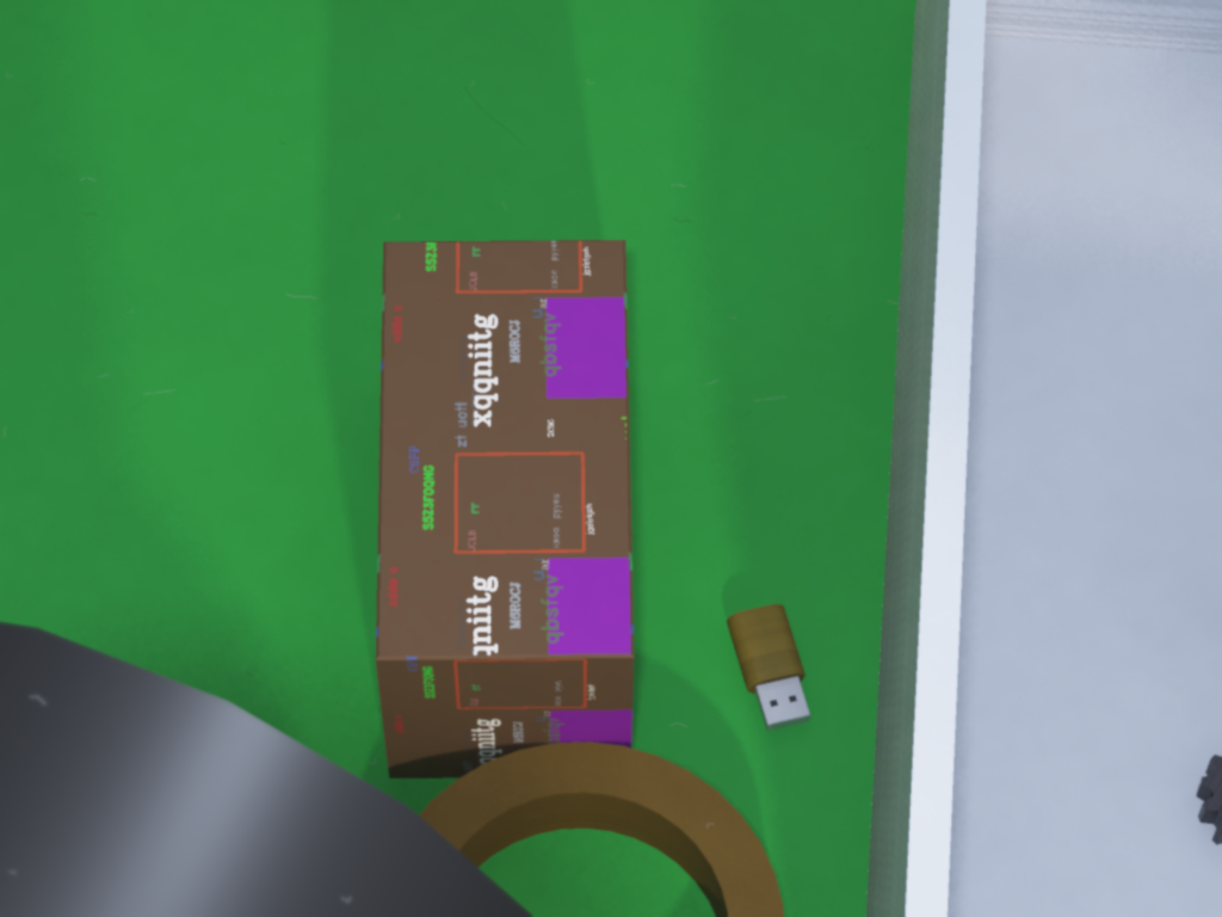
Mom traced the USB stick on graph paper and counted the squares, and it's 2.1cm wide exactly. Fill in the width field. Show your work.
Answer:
Physical size = 2.1 cm (as stated)
No estimate is needed, so the answer is 2.1 cm.
